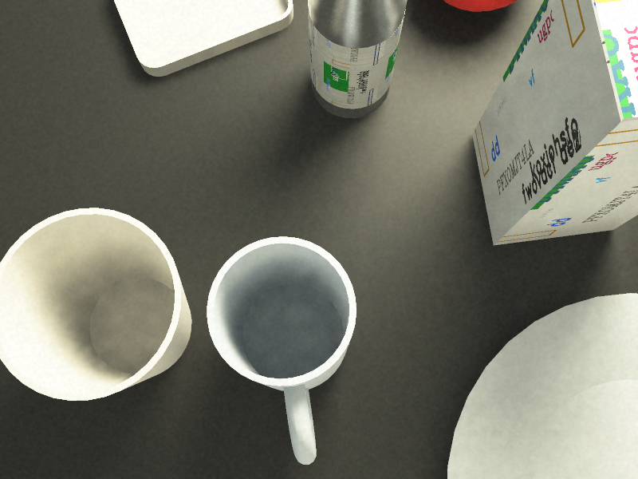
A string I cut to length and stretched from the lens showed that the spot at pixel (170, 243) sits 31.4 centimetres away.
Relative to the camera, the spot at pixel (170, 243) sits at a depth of 31.4 centimetres.
